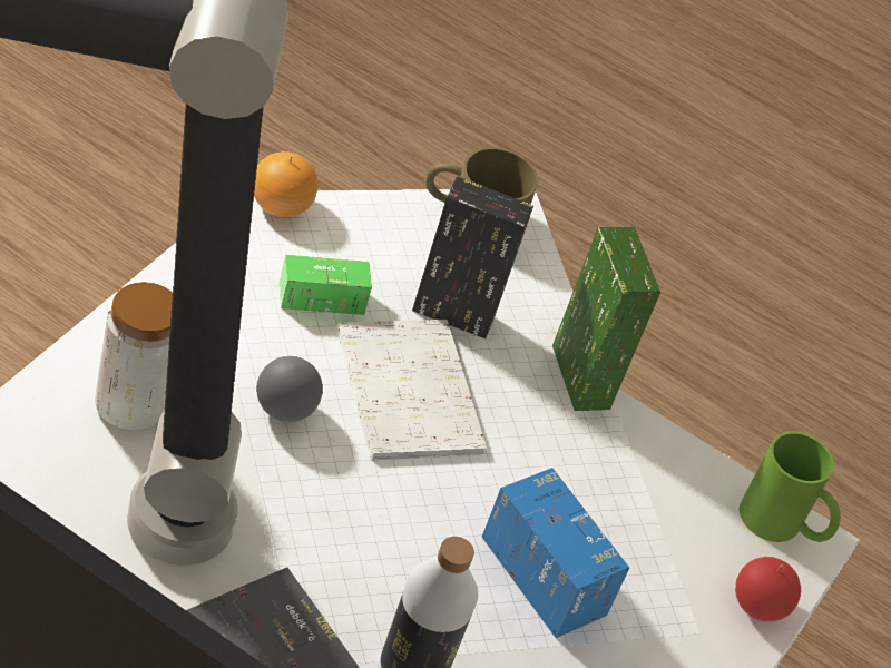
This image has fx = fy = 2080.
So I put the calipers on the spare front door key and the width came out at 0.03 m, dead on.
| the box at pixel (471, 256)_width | 0.09 m |
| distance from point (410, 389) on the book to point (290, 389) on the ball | 0.15 m |
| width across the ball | 0.07 m |
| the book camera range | 2.15 m |
